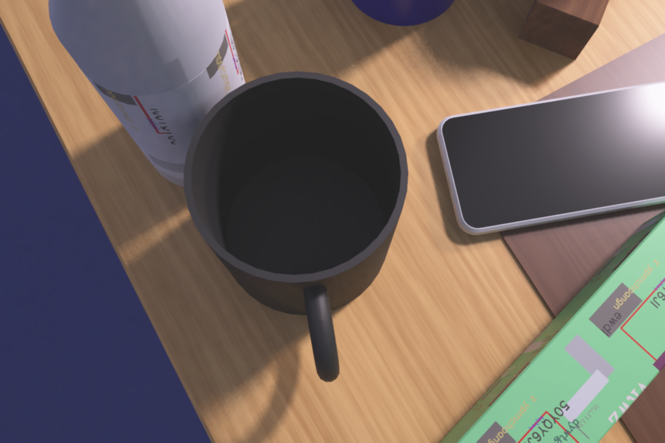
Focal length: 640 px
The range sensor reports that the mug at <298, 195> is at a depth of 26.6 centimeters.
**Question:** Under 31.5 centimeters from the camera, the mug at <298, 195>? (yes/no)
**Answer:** Yes

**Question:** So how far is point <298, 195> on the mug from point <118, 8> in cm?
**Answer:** 12 centimeters

